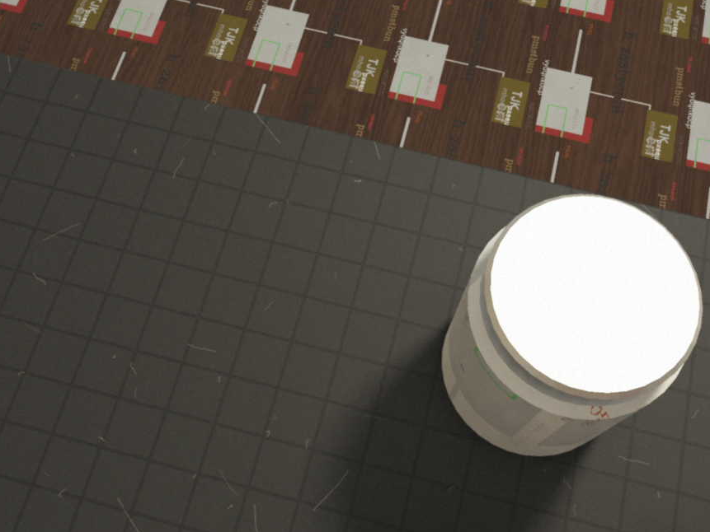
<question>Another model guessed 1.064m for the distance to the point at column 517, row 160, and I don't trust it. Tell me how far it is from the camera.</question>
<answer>approximately 1.325m</answer>
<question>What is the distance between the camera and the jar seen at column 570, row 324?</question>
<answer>approximately 0.29m</answer>
